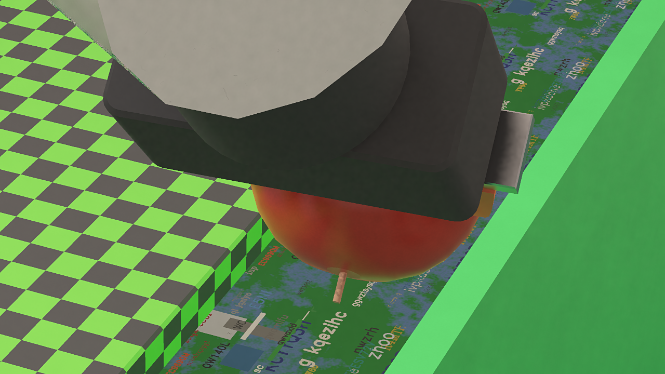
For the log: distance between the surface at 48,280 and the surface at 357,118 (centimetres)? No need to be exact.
69
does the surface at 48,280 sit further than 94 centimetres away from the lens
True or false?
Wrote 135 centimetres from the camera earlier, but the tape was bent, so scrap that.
True.
